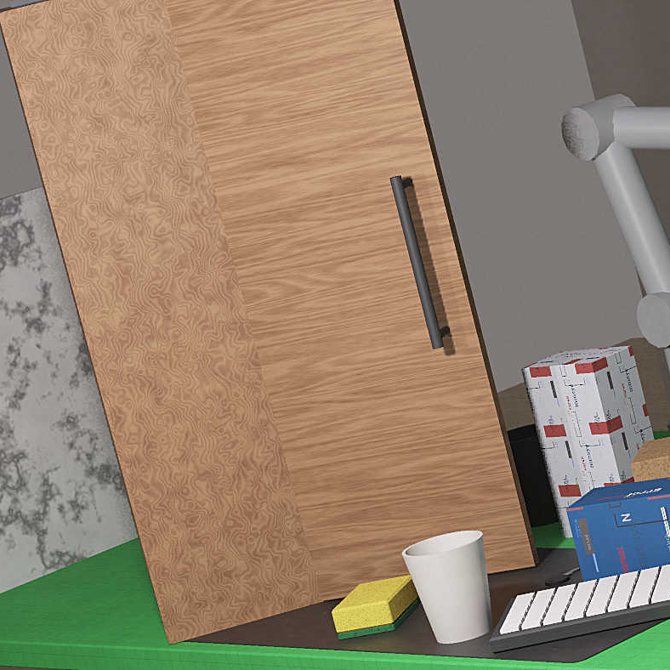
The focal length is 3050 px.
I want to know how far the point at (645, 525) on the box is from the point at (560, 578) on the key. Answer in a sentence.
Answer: A straight line from the point at (645, 525) on the box to the point at (560, 578) on the key would be 0.4 feet long.
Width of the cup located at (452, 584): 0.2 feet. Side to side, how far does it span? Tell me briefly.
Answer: Edge to edge, the cup located at (452, 584) spans 0.2 feet.
